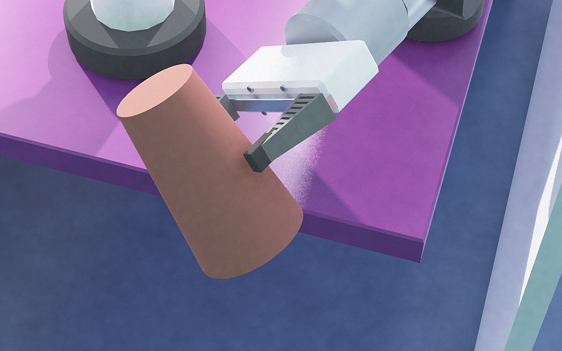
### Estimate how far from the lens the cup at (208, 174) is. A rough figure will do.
0.59 m

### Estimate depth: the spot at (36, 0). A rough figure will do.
0.93 m

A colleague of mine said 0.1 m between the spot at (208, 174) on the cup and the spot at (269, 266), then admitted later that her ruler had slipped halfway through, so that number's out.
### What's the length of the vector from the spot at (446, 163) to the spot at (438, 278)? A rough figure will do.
0.81 m

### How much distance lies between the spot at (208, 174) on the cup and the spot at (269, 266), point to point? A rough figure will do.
1.03 m

